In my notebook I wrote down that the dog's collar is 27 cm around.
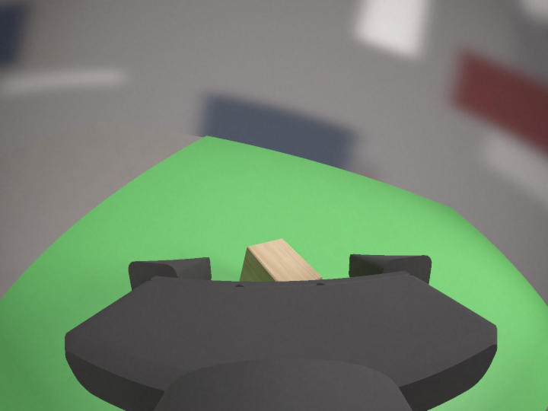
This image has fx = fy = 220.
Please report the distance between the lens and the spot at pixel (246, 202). Around 32 cm.
